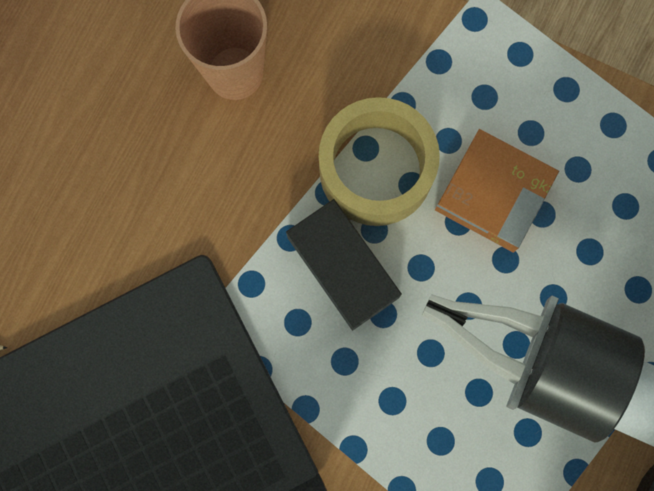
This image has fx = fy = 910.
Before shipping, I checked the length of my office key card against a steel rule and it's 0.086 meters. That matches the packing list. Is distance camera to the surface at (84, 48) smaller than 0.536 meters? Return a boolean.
false

